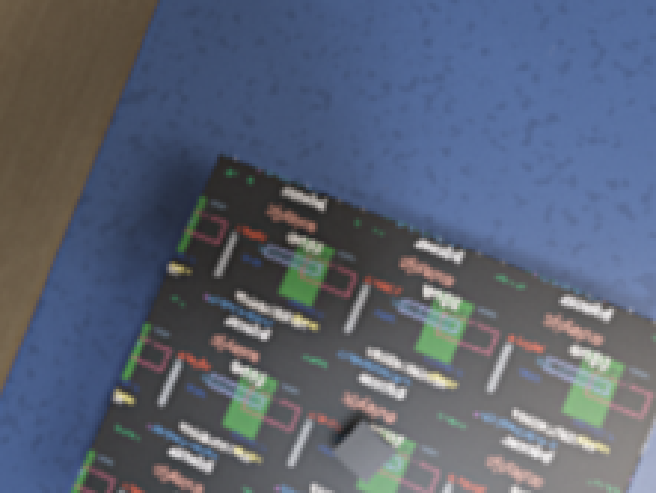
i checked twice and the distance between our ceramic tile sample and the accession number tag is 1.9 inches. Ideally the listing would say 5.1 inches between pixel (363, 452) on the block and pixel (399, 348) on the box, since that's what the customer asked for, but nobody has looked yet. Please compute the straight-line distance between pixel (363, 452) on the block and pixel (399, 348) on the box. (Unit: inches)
about 2.2 inches

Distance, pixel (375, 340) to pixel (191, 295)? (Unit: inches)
about 3.8 inches

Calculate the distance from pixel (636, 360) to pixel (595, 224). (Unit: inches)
about 3.9 inches

